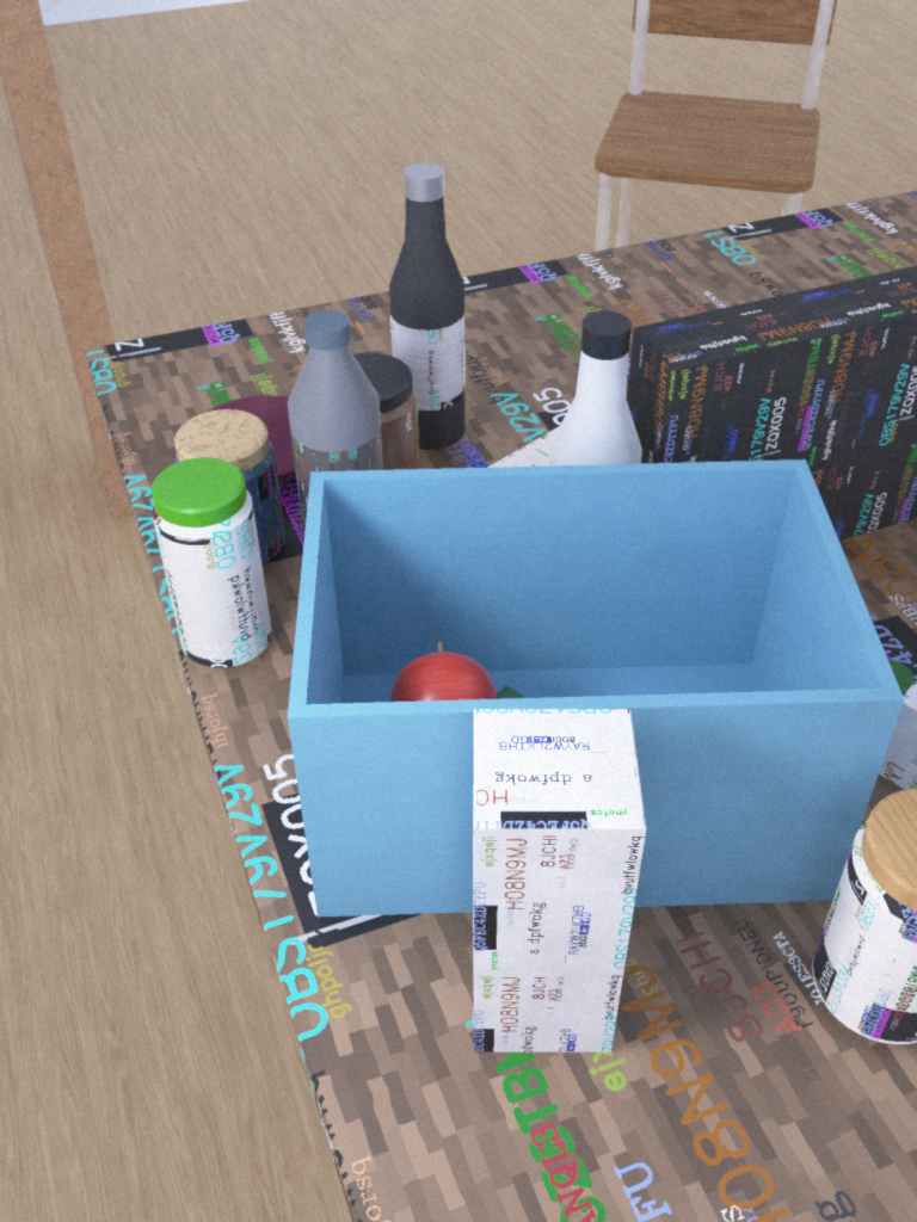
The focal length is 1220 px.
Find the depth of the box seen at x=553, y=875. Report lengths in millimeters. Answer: 537 mm
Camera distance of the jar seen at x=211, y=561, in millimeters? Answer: 783 mm
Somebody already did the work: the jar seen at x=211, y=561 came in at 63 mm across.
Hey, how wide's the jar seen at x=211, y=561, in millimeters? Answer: 63 mm
